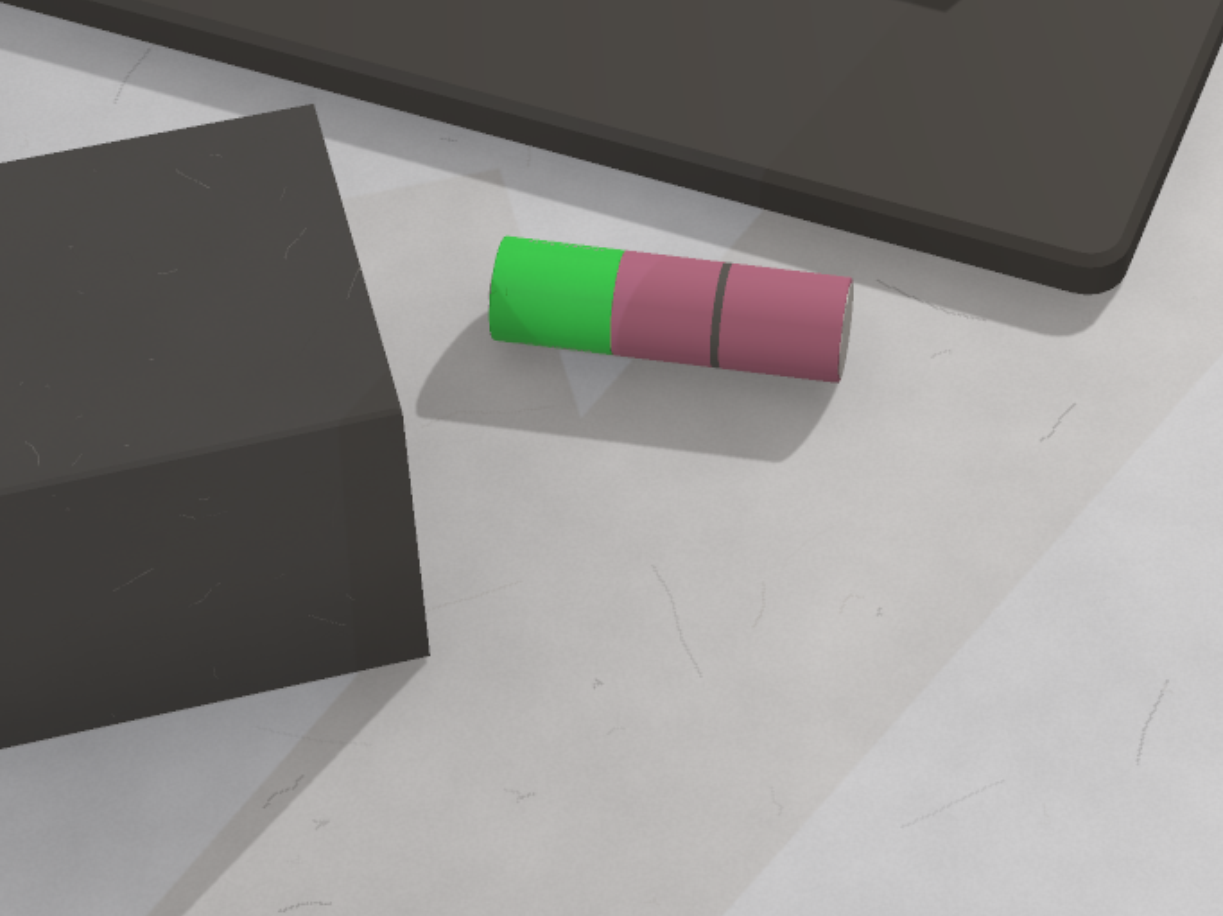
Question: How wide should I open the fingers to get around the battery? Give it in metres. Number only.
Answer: 0.021

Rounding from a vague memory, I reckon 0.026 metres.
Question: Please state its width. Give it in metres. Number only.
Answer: 0.021

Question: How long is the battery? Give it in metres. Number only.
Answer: 0.071

